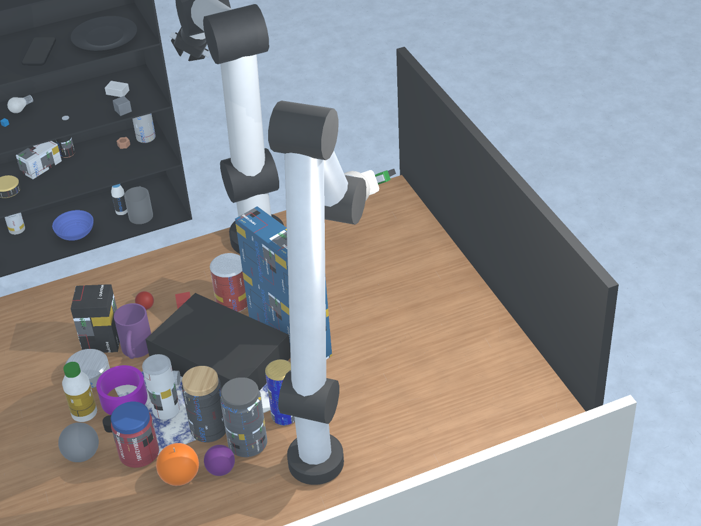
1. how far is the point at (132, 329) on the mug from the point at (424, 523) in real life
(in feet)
2.4
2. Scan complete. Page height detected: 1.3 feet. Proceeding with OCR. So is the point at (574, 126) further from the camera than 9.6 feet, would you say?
yep
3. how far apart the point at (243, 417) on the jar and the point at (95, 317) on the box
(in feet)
1.4
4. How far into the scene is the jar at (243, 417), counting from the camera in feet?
7.2
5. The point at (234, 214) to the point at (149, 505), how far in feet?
7.2
